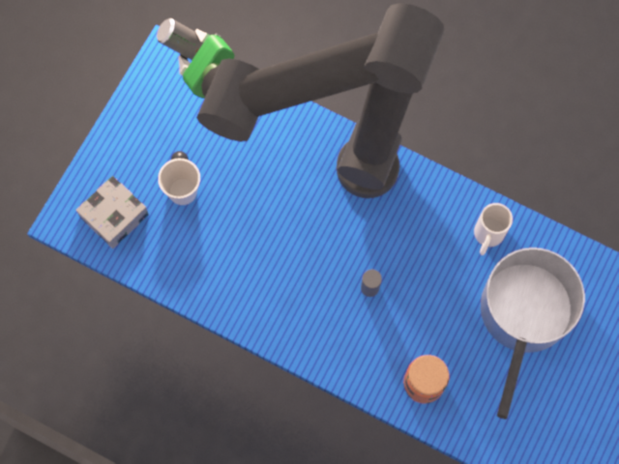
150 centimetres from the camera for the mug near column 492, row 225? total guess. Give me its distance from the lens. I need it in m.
2.72 m
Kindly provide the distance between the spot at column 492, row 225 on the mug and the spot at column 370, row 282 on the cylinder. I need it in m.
0.32 m
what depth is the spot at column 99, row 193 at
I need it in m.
2.68 m
